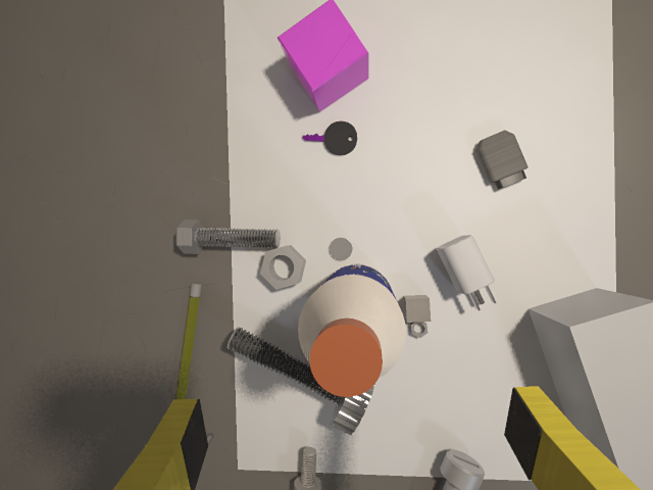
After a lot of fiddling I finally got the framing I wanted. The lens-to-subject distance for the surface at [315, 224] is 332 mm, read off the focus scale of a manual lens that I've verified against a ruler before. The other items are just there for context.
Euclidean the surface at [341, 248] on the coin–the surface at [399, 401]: 136 mm.
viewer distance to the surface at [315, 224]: 332 mm.
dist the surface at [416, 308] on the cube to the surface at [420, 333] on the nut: 27 mm.
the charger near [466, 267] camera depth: 286 mm.
